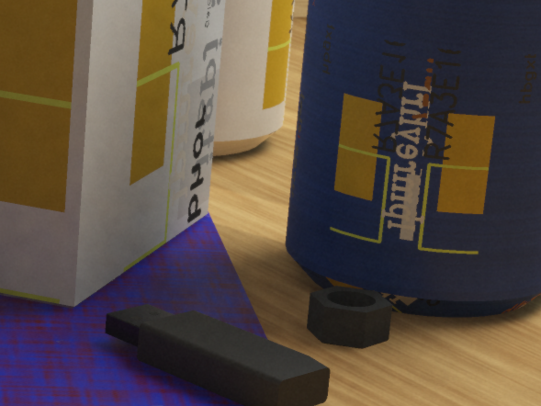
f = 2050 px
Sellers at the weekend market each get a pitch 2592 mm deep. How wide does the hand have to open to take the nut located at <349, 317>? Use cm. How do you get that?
Distance from the camera ≈ 45.0 cm
Endpoints: (309, 311), (390, 323)
Size in pixels = √((390 − 309)² + (323 − 311)²) = 82 px
True size = distance from the camera × size in pixels / focal length = 45.0 × 82 / 2050 = 1.8 cm
